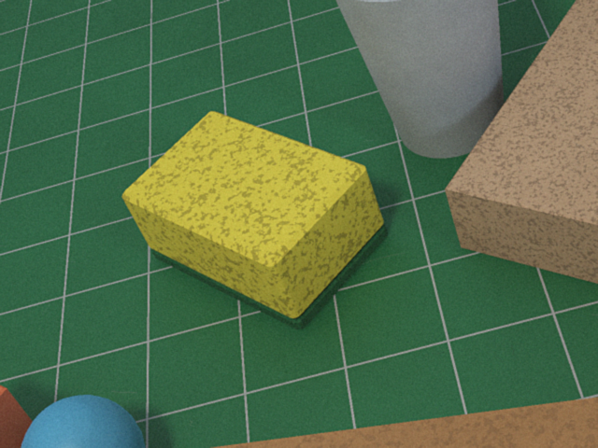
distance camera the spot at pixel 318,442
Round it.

18 centimetres

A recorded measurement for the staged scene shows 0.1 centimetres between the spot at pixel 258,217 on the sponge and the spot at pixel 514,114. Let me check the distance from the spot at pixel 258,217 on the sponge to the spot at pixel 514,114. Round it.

About 11 centimetres, going by the photo. Is 0.1 centimetres a typo?

